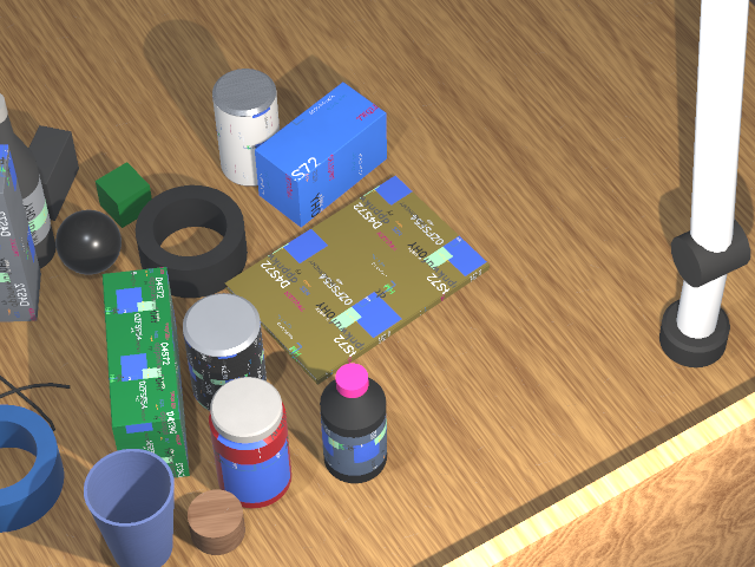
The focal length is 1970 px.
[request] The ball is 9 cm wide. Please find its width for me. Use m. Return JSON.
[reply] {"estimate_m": 0.09}
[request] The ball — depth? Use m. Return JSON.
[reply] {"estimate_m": 2.77}
